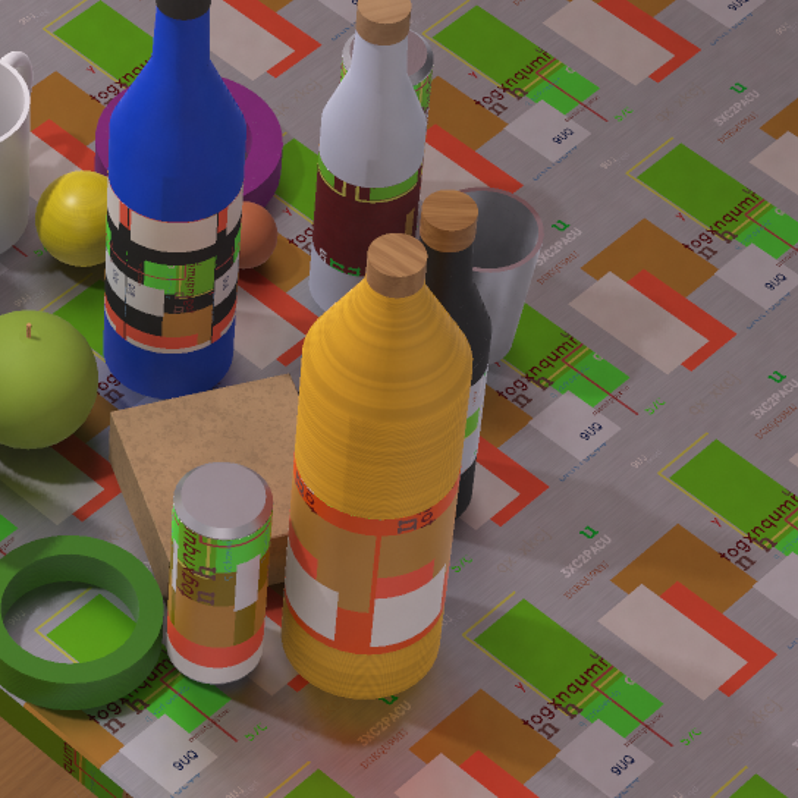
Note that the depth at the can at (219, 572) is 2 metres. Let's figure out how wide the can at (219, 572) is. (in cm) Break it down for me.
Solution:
Distance = 200.0 cm (given)
Opposite edges: (171, 571), (267, 575)
Size in pixels = sqrt((267 - 171)**2 + (575 - 571)**2) = 96 px
Focal length ~ 4520 px
Actual size = distance * size in pixels / focal length = 200.0 * 96 / 4520 = 4.2 cm
